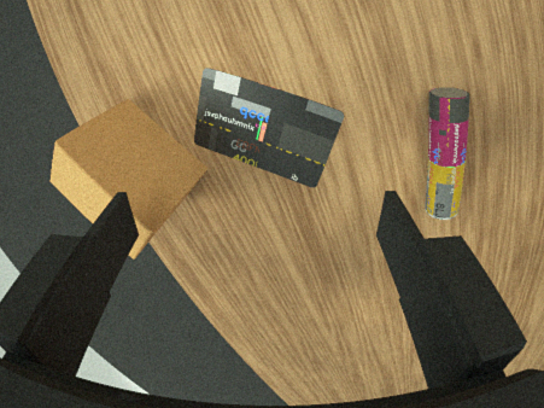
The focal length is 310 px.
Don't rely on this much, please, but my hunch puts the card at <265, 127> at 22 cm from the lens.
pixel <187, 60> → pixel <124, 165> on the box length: 7.2 cm.
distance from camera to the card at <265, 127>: 17.5 cm.
